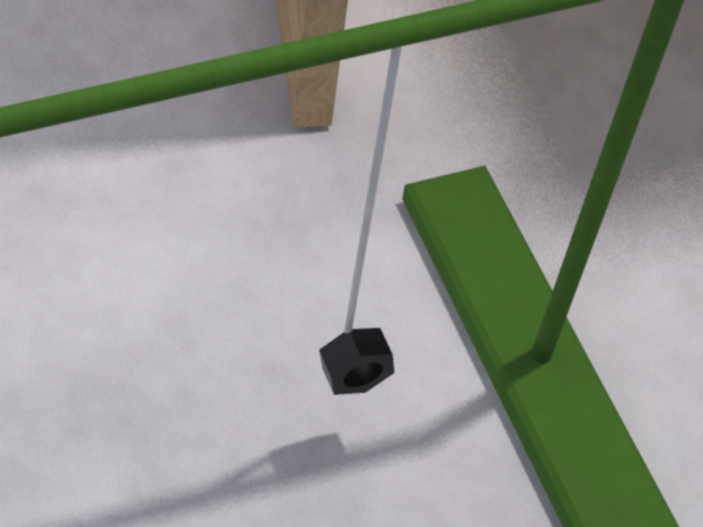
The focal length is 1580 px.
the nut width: 0.8in
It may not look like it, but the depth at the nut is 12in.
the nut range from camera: 12in
